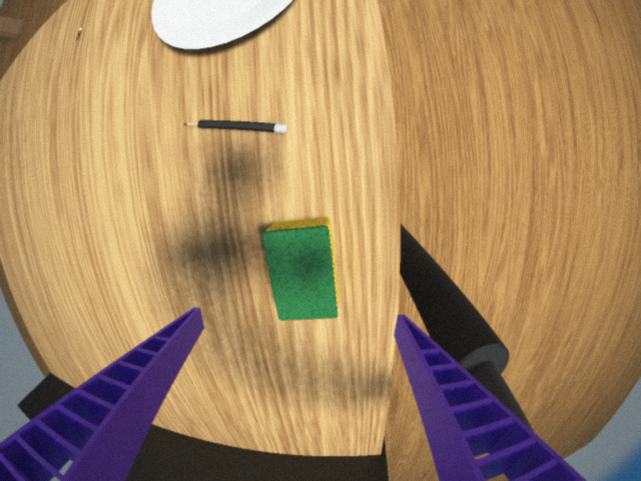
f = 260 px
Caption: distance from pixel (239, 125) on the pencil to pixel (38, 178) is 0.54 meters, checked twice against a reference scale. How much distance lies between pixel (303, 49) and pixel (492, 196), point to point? 1.216 meters
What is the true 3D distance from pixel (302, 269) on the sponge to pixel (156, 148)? 0.259 meters
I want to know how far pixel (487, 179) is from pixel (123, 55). 1.391 meters
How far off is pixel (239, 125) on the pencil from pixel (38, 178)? 0.54 meters
